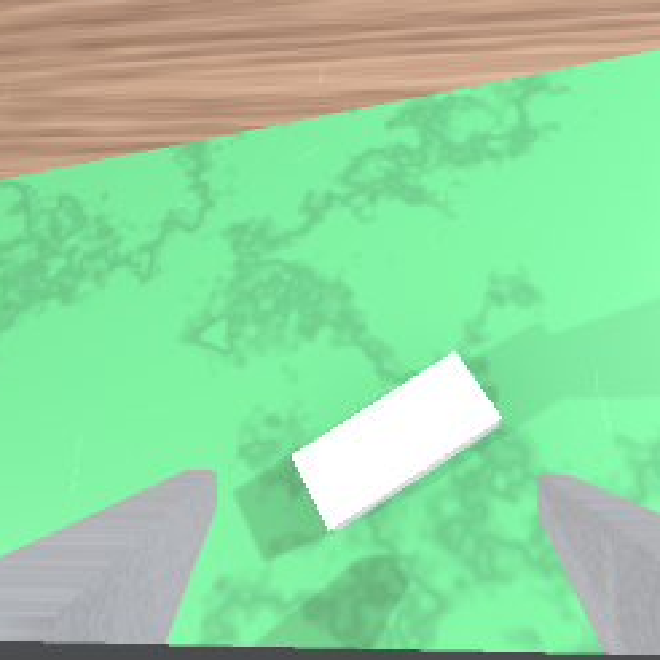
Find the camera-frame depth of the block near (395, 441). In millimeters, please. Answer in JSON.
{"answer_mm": 165}
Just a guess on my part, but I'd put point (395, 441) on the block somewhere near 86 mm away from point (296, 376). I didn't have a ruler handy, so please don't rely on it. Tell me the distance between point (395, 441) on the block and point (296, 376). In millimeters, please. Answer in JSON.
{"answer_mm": 45}
